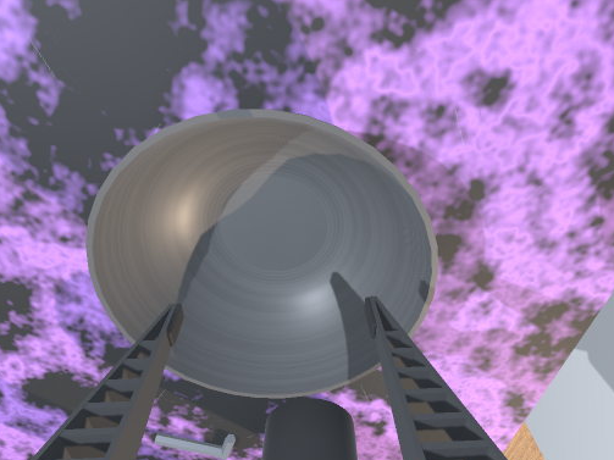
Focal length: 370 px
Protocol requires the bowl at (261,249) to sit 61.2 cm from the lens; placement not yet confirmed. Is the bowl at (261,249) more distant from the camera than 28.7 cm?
No.
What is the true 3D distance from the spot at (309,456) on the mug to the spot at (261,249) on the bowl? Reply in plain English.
Going straight from the spot at (309,456) on the mug to the spot at (261,249) on the bowl covers 16.2 cm.
